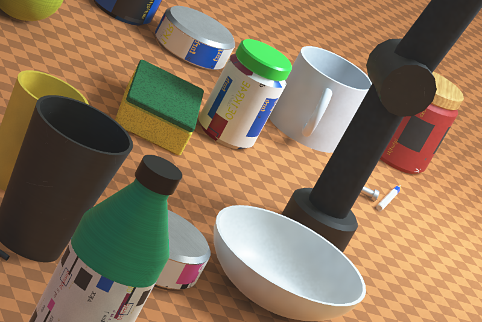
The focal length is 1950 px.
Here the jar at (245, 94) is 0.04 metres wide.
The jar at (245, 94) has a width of 0.04 metres.
